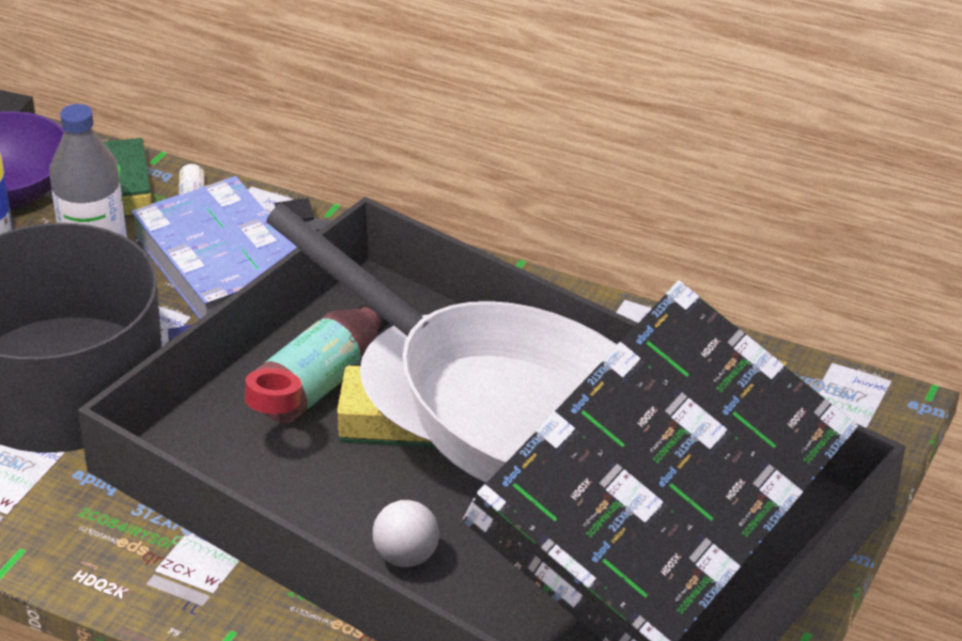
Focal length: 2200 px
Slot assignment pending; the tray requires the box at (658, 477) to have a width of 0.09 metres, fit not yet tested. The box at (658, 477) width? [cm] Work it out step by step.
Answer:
Depth ≈ 175.1 cm
Opposite edges: (568, 396), (752, 551)
Size in the image = √((752 - 568)² + (551 - 396)²) = 241 px
Real size = depth · size in the image / focal length = 175.1 · 241 / 2200 = 19.2 cm
